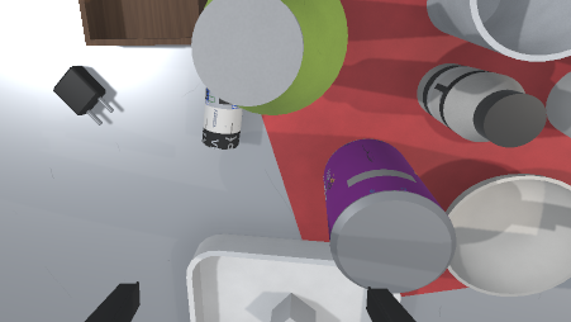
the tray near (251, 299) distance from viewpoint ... 37.7 centimeters
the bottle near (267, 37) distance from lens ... 8.6 centimeters
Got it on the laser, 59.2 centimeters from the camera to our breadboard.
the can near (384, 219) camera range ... 21 centimeters
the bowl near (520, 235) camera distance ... 32.6 centimeters
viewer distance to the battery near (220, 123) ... 27.5 centimeters
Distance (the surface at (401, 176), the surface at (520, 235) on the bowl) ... 17.2 centimeters
